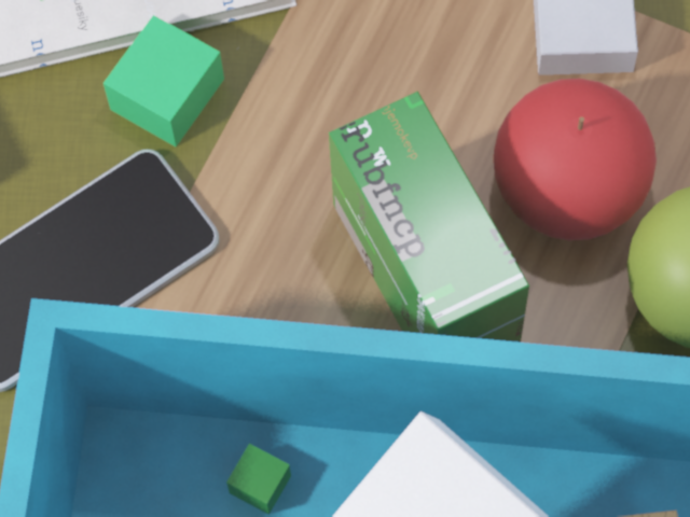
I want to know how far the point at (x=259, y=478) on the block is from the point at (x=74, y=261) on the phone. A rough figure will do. about 6 inches
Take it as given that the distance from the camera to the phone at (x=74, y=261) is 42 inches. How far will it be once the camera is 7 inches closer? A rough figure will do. 35 inches
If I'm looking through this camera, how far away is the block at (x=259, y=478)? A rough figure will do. about 40 inches
